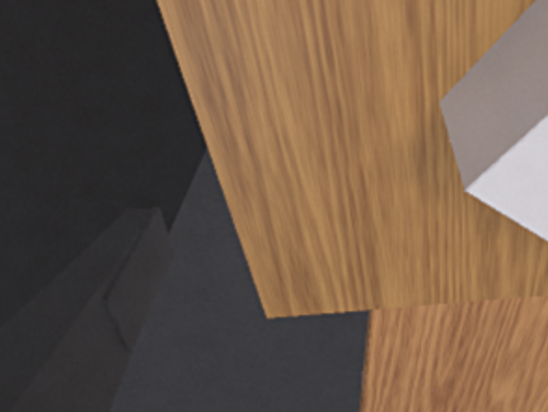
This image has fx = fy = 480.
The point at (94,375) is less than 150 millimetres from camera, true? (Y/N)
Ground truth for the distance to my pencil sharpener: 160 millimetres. Y
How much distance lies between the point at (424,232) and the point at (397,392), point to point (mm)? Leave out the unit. 204
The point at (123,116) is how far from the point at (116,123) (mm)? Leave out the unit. 23
